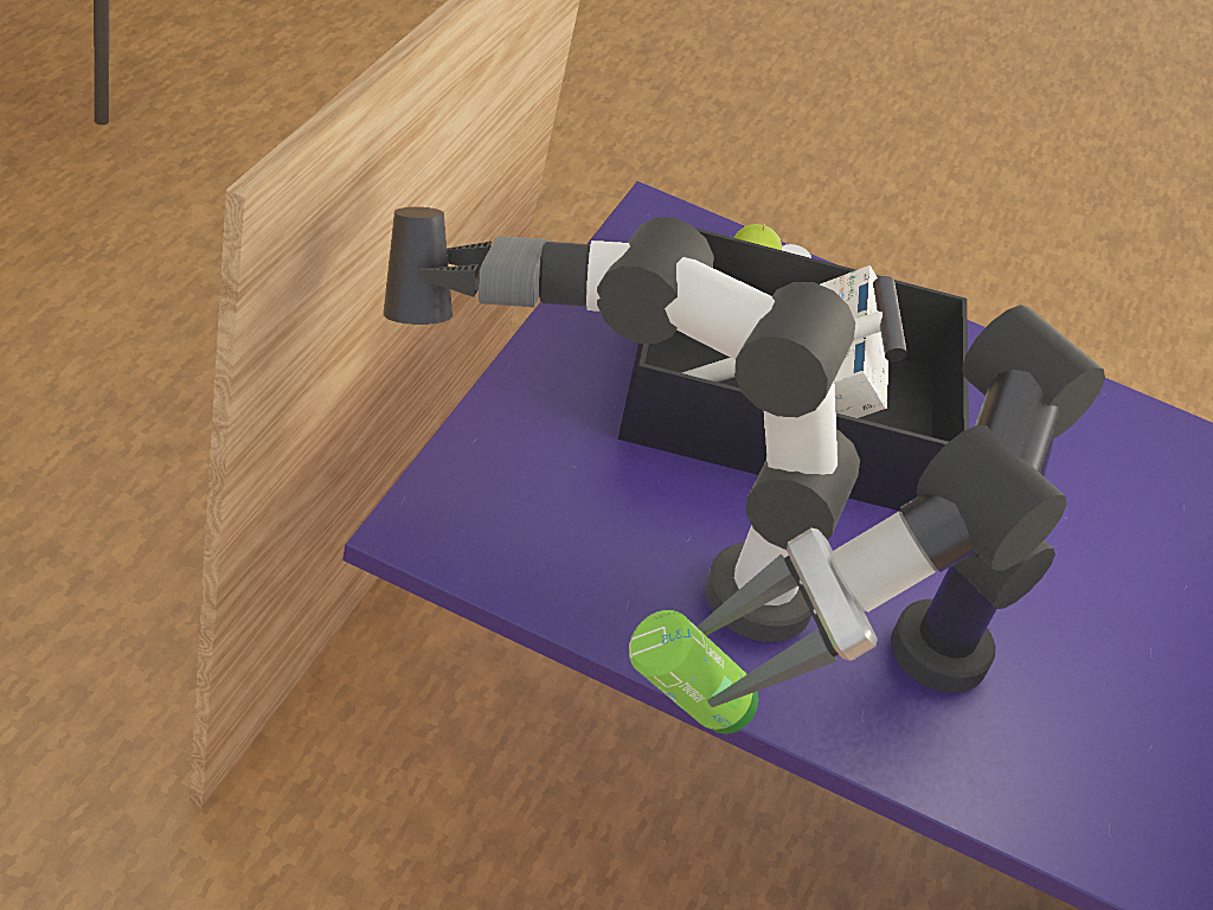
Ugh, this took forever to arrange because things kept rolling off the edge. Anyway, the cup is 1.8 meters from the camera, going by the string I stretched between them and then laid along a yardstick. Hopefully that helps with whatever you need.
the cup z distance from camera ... 1.8 meters
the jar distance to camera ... 1.48 meters
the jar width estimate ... 0.06 meters
